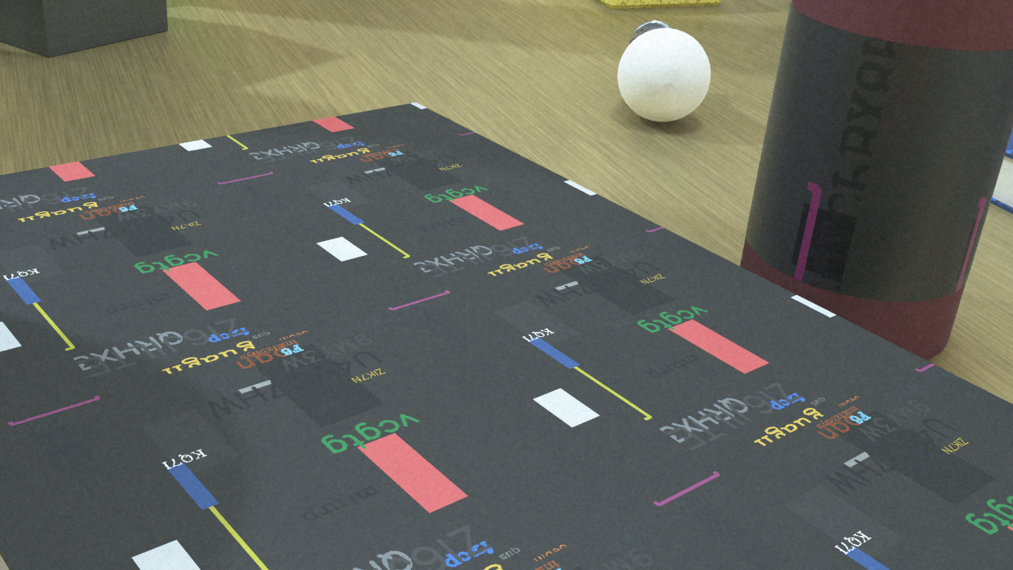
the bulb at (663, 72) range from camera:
13.2 in
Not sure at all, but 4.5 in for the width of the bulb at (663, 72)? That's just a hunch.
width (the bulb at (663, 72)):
1.1 in
